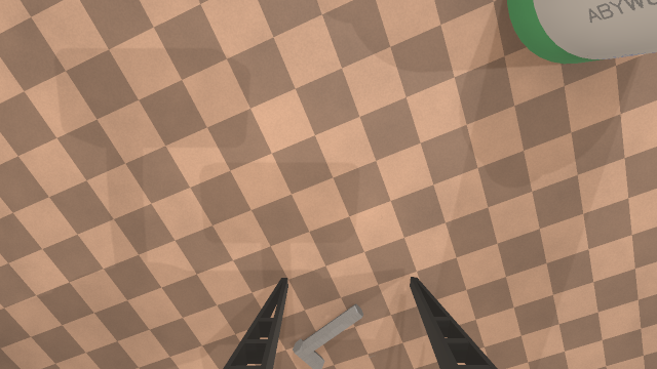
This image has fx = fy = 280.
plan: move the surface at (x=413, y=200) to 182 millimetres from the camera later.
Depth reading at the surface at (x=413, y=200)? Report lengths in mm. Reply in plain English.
The depth is 145 millimetres.
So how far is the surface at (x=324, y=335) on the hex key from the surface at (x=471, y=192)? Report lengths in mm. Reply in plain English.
That's roughly 115 millimetres.
